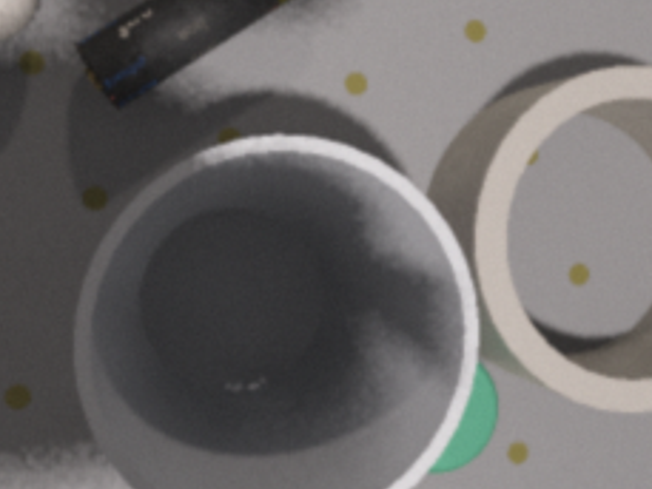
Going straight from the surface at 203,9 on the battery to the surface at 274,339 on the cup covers 95 millimetres.
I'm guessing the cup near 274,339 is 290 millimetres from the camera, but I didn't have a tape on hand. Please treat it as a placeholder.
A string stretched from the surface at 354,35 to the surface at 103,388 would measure 141 millimetres.
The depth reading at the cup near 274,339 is 308 millimetres.
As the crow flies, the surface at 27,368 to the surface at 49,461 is 27 millimetres.
